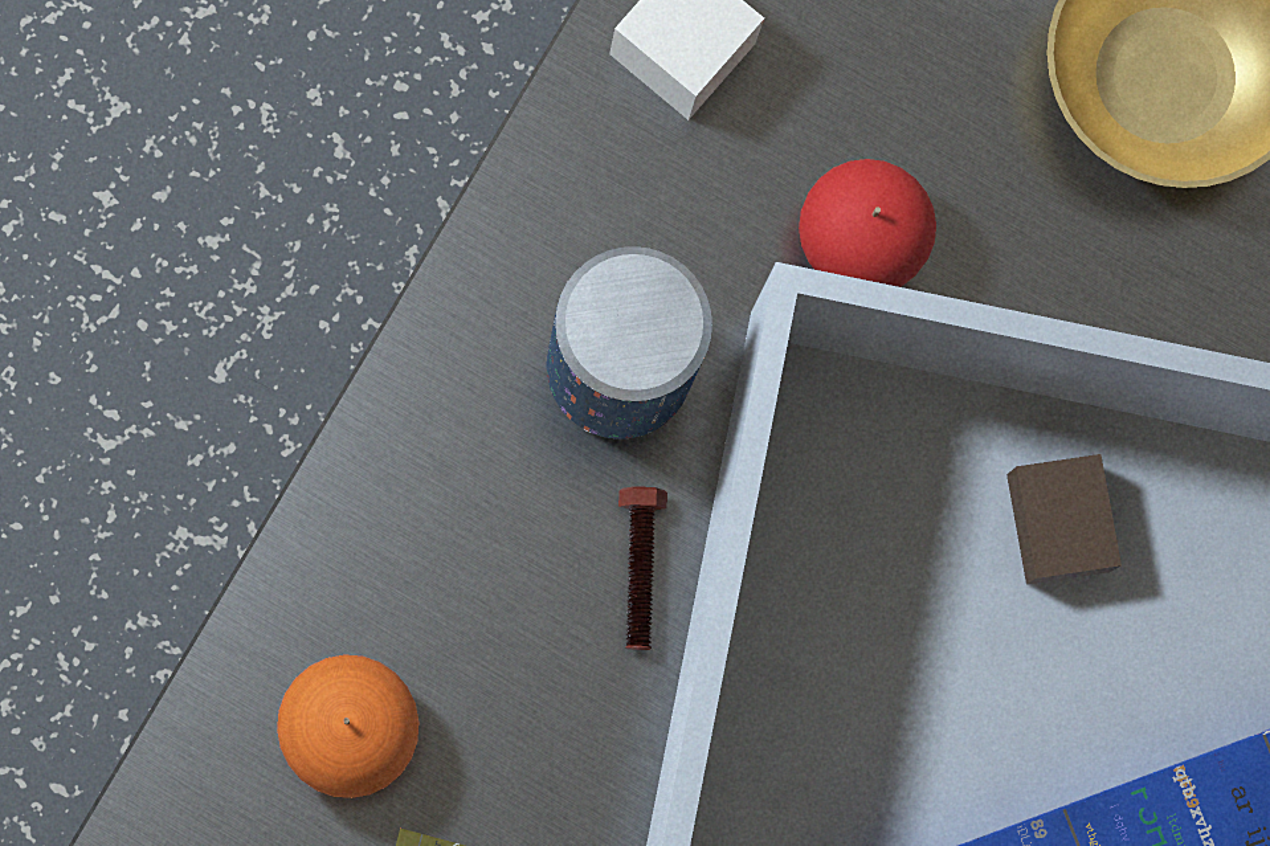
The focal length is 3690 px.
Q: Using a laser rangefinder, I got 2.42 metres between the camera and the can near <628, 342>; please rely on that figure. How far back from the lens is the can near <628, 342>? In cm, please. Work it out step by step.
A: Depth = 242.0 cm (given)
There's nothing to calculate: the depth is 242.0 cm.
